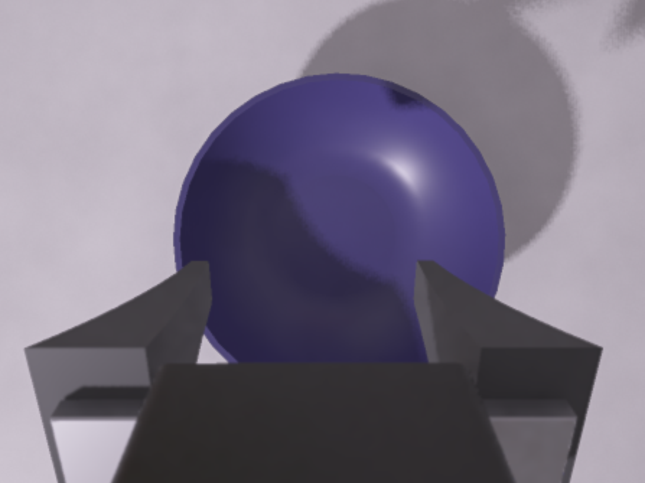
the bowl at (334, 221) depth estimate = 10 inches
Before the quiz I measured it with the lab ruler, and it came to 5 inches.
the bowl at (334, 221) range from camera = 5 inches
